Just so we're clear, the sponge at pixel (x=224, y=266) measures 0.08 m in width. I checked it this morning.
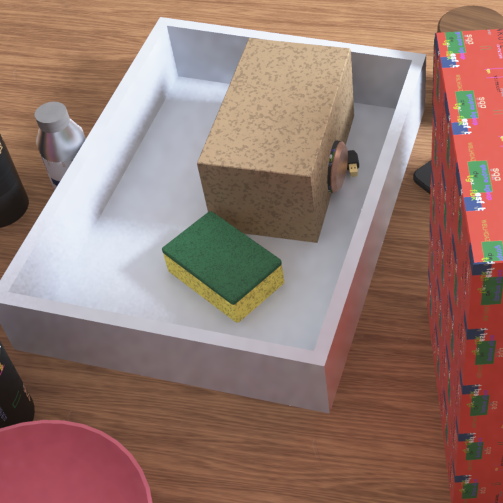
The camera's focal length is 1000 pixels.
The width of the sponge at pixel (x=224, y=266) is 0.08 m.
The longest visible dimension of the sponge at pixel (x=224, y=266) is 0.12 m.
